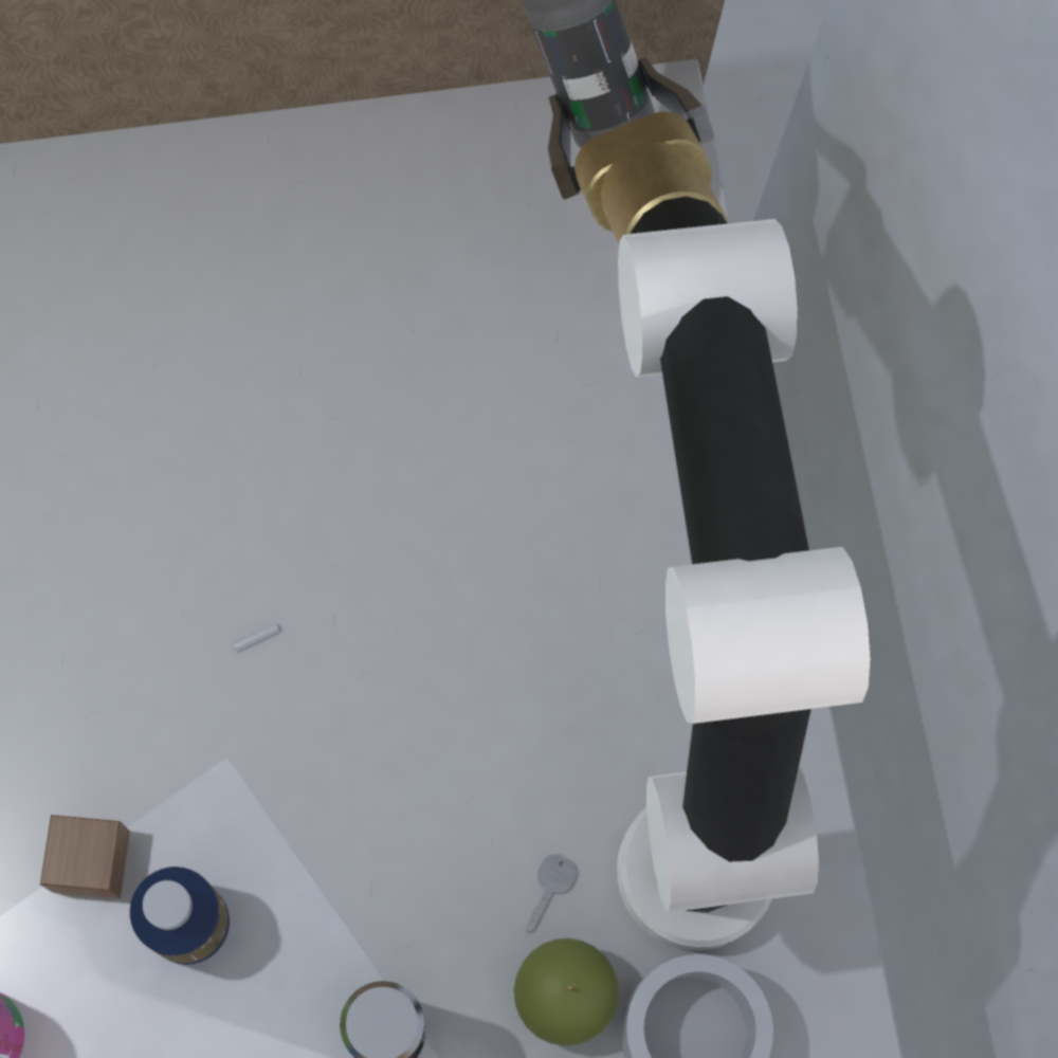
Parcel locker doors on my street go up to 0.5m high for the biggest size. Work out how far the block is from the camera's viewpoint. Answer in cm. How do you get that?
Physical size: about 5.5 cm
Endpoints: (45, 851), (125, 862)
Apparent size = sqrt((125 - 45)^2 + (862 - 851)^2) = 81 px
Focal length: about 2020 px
Depth = focal length * physical size / apparent size = 2020 * 5.5 / 81 = 137.2 cm
